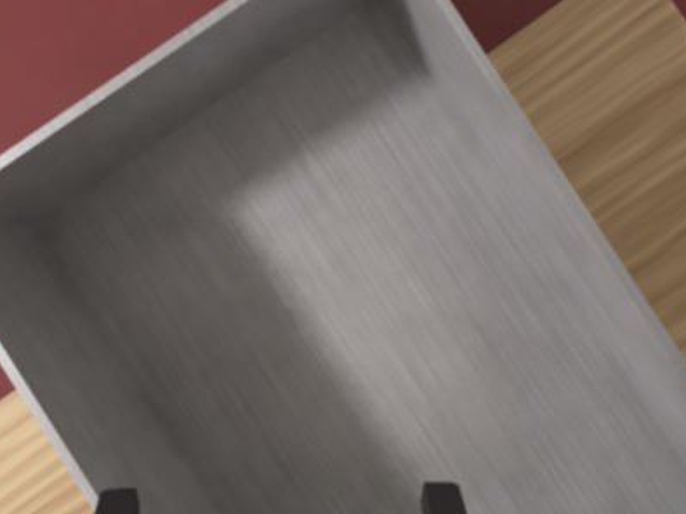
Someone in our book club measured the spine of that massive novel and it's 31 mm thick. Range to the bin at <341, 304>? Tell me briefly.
Roughly 271 mm.
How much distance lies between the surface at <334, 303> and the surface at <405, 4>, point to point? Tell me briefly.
approx 97 mm
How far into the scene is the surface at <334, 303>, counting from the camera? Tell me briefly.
Somewhere near 271 mm.
